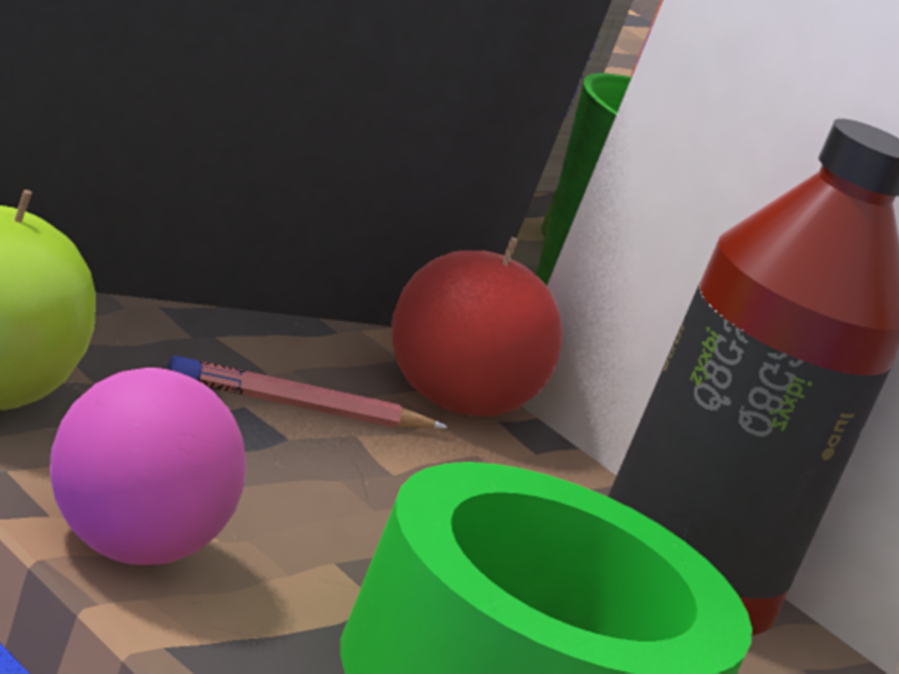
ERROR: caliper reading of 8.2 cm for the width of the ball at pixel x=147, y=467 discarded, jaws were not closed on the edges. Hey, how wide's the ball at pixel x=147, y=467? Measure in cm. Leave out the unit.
5.5
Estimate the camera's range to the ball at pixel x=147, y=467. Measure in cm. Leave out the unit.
68.9
